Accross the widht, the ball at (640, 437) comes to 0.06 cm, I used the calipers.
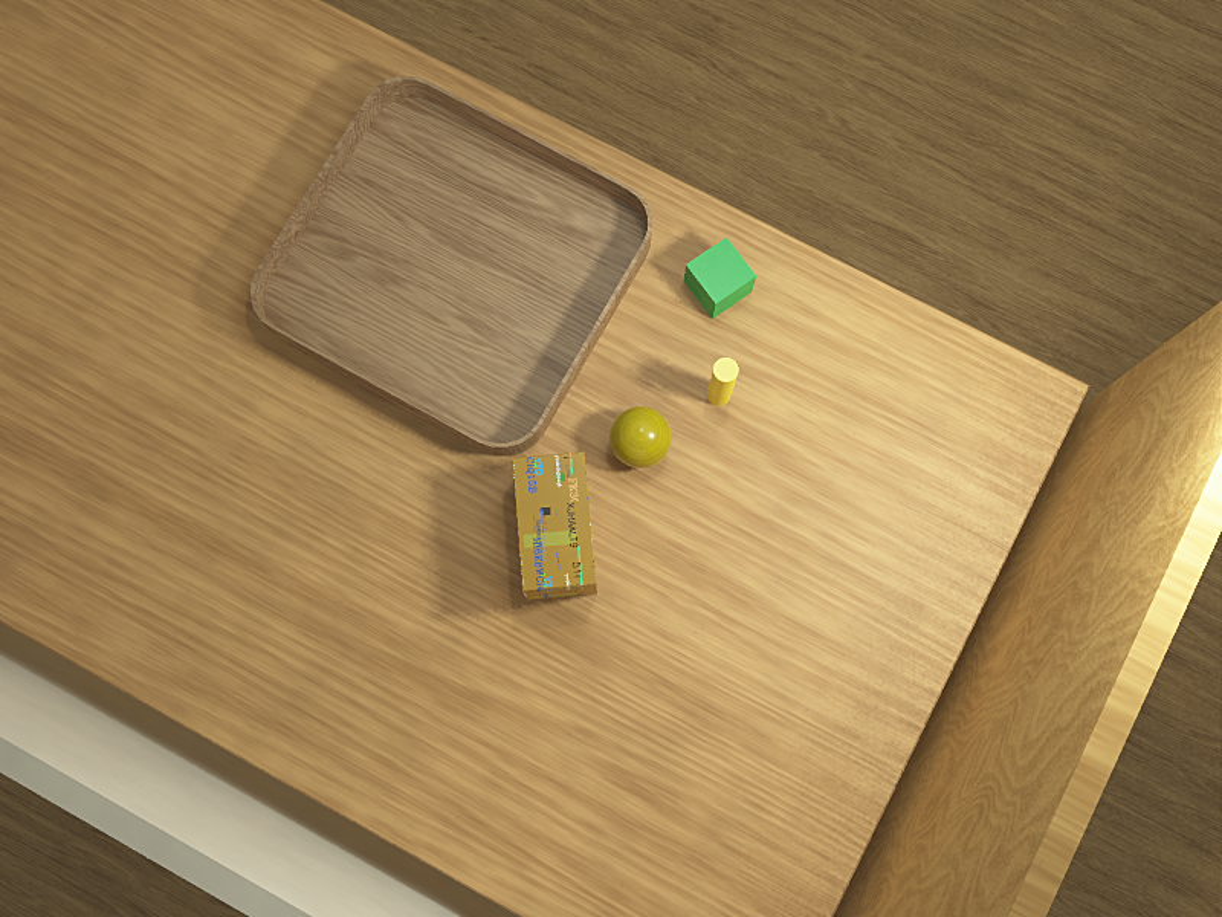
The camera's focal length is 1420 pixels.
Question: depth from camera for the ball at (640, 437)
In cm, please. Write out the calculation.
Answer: 0.06 cm can't be right, so I'll go by the picture.
Physical size ≈ 5.5 cm
Endpoints: (610, 437), (671, 437)
Size in the image = 671 - 610 = 61 px
Depth = focal length * physical size / size in the image = 1420 * 5.5 / 61 = 128.0 cm
